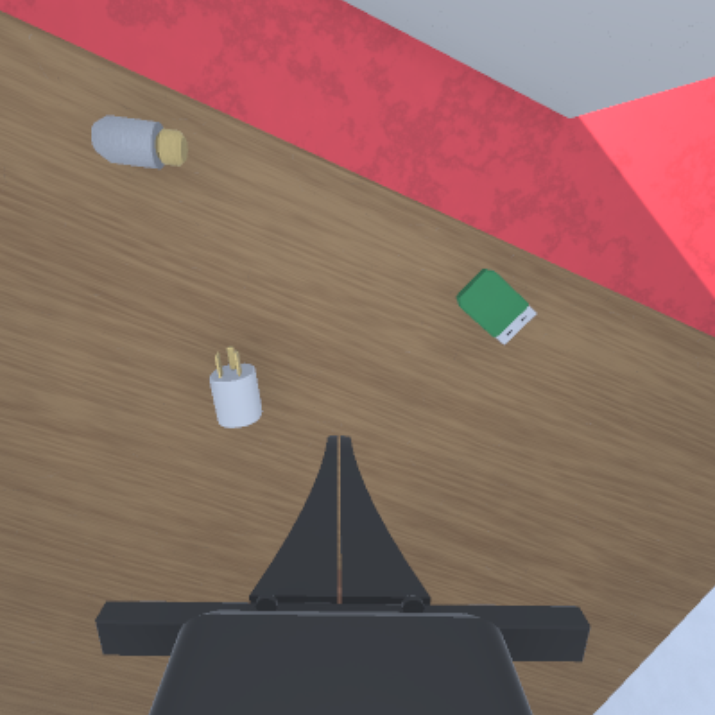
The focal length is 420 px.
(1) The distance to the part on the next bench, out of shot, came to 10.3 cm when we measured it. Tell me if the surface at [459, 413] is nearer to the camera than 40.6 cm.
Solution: Yes.
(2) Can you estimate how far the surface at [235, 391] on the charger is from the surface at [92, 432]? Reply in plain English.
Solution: A string stretched from the surface at [235, 391] on the charger to the surface at [92, 432] would measure 13 cm.
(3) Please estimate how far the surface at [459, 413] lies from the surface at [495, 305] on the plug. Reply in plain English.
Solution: In the real scene, the surface at [495, 305] on the plug and the surface at [459, 413] are separated by 8.7 cm, point to point.
